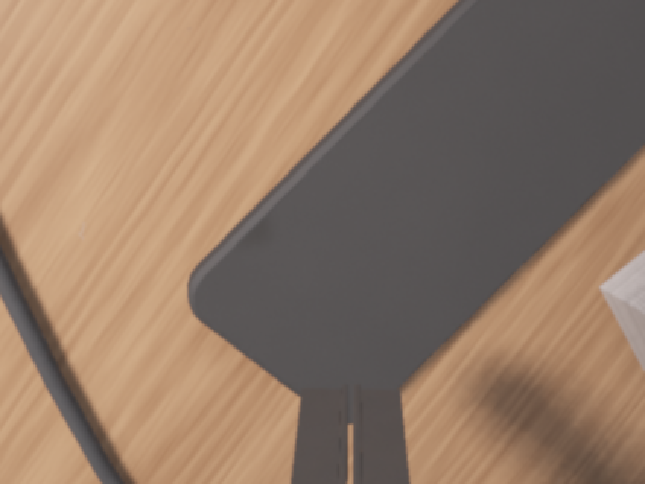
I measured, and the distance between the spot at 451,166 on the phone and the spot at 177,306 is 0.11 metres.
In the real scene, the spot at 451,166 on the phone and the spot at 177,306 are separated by 0.11 metres, point to point.
